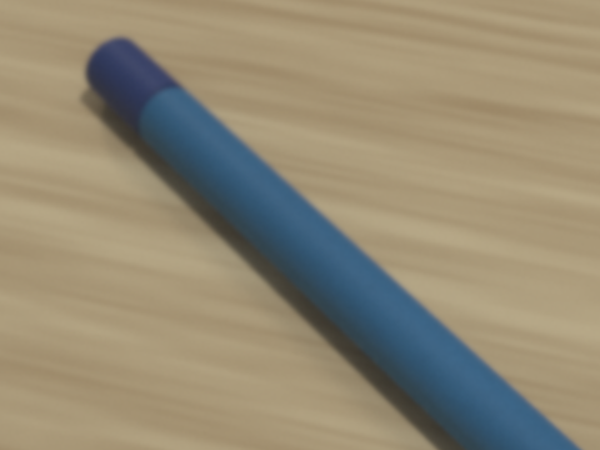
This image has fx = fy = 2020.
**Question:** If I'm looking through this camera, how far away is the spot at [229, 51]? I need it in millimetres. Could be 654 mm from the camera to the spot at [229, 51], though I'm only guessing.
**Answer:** ~257 mm

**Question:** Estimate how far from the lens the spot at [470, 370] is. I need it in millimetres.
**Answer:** ~200 mm

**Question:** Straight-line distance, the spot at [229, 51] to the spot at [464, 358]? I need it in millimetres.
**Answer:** ~70 mm

